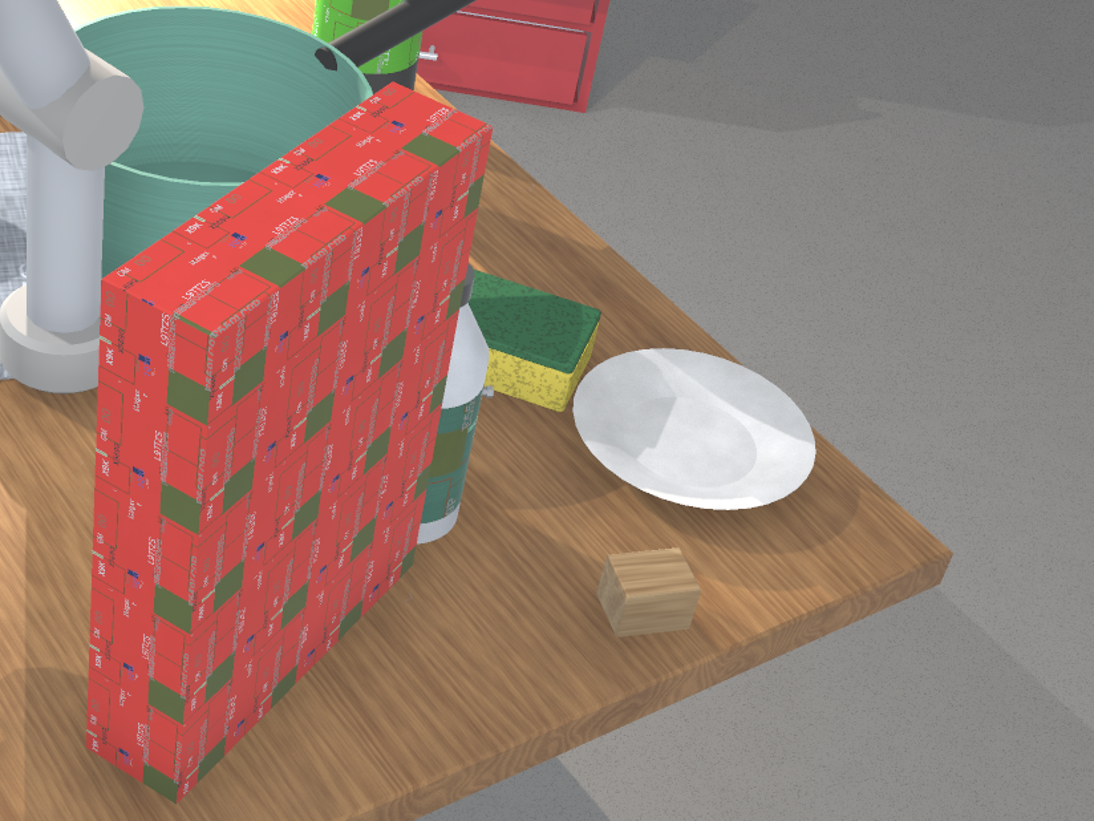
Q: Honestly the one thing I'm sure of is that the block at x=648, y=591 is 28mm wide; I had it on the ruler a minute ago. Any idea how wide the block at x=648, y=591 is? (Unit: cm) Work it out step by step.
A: True size = 2.8 cm (given)
No estimate is needed, so the answer is 2.8 cm.
